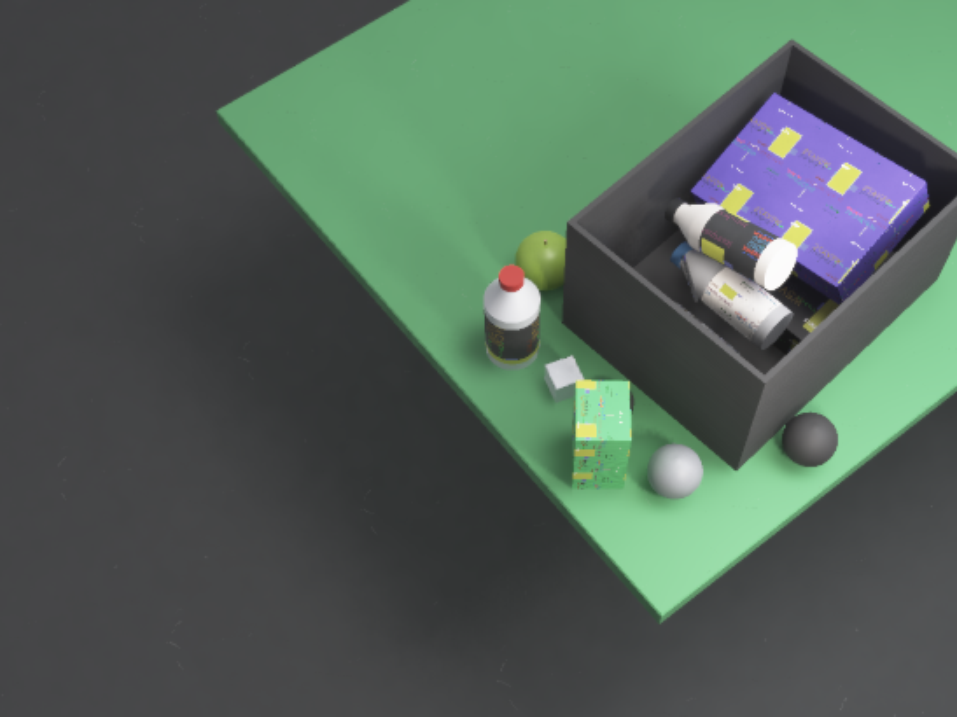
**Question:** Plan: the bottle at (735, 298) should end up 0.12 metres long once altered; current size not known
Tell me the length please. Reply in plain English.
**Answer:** The true length of the bottle at (735, 298), not its pixel size, is 0.16 metres.

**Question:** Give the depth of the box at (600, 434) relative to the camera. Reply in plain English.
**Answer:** Along the camera's viewing axis, the box at (600, 434) is 1.5 metres out.

